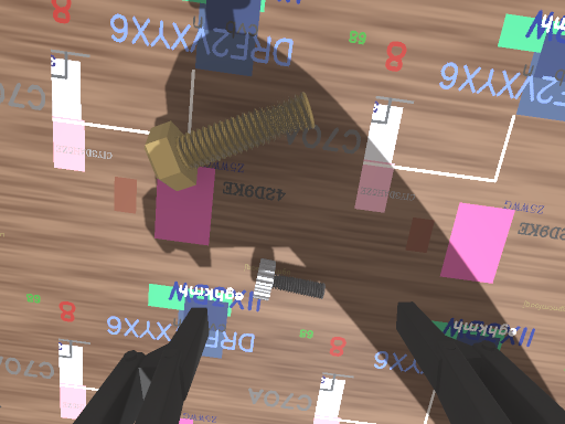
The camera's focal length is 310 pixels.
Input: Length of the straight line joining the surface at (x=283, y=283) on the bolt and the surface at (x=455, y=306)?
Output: 0.116m
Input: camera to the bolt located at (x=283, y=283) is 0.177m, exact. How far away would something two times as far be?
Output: 0.354m
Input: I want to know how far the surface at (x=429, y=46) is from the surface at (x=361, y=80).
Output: 0.038m
